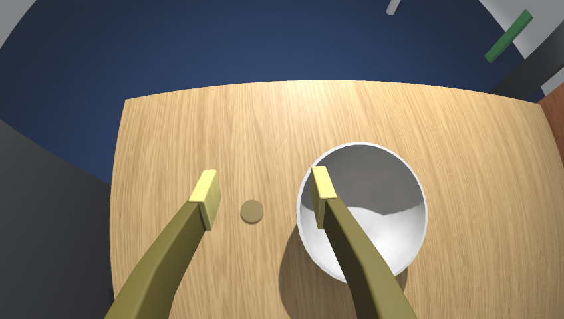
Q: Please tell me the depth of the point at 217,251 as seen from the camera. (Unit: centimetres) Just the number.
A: 21.8
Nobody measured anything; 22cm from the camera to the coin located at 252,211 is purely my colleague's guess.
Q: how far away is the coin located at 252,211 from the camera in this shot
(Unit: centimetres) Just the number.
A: 23.3
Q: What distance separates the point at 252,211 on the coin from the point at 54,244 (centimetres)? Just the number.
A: 54.7
